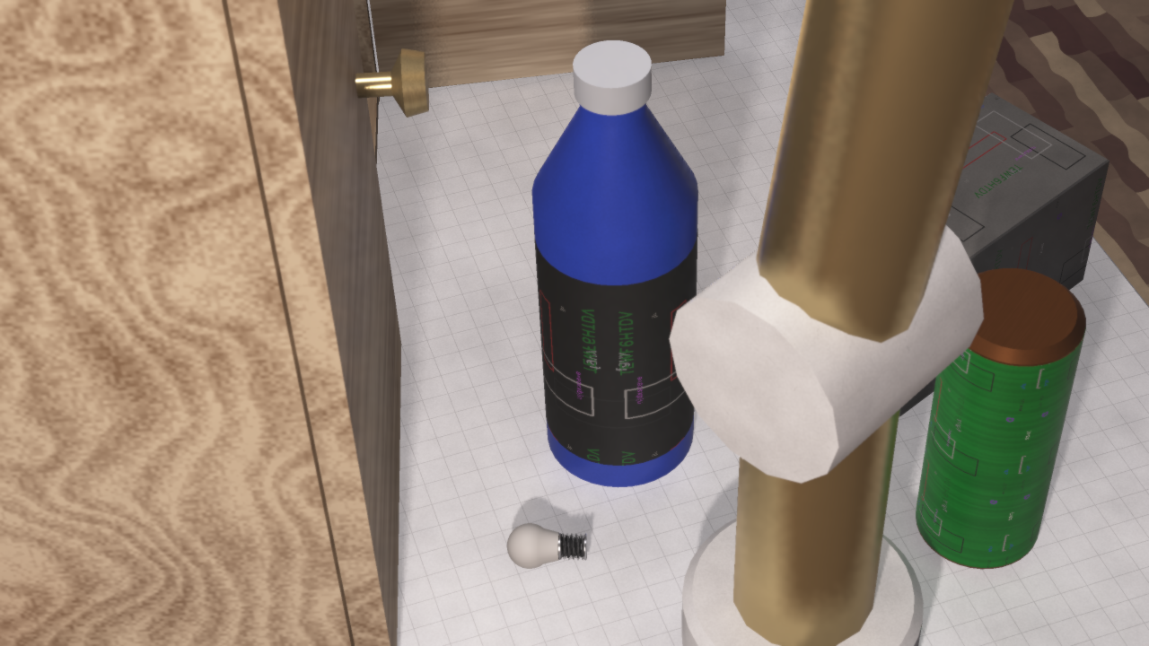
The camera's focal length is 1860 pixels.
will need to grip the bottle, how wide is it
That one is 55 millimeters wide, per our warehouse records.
No need to estimate: it's 55 millimeters.

